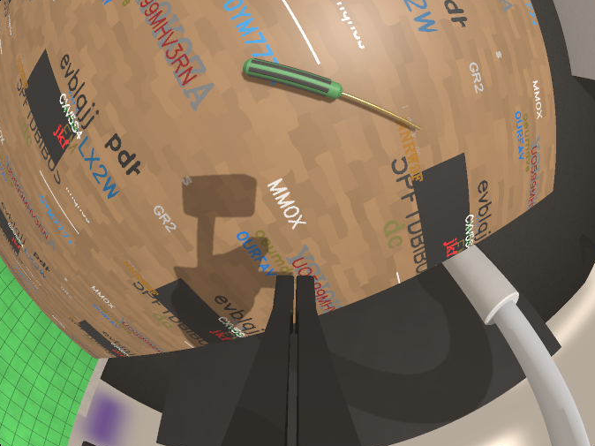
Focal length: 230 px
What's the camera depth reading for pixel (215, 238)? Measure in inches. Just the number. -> 8.2
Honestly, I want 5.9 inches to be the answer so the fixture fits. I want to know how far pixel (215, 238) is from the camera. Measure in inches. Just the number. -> 8.2
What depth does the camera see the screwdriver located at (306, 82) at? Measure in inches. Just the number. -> 5.3
